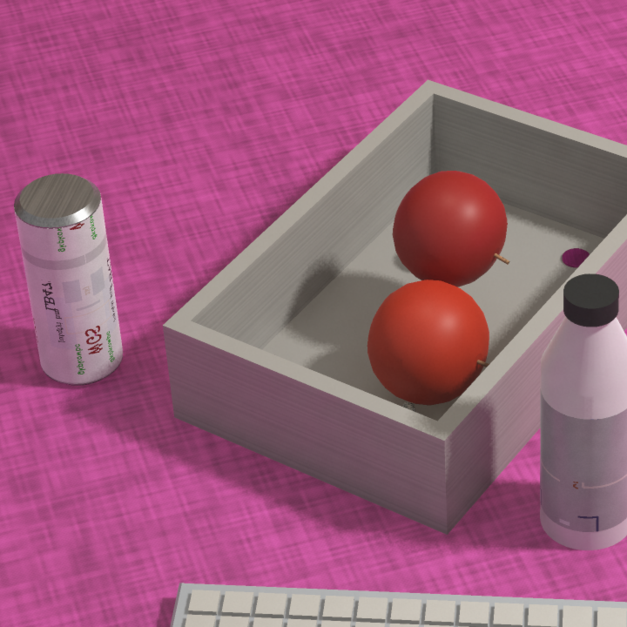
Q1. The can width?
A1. 0.05 m.

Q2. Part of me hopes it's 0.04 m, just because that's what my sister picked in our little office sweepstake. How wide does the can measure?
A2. 0.05 m.

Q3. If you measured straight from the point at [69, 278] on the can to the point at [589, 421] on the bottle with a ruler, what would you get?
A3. 0.34 m.

